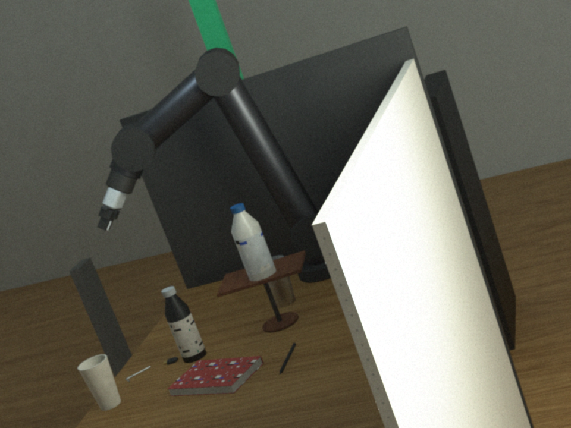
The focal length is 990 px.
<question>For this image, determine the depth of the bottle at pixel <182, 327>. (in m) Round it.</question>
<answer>2.2</answer>
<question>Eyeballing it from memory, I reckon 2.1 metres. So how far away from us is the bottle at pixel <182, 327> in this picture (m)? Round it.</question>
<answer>2.2</answer>
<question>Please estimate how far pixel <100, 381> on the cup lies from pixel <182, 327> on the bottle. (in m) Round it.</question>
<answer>0.2</answer>
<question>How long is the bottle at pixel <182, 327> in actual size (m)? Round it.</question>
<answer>0.2</answer>
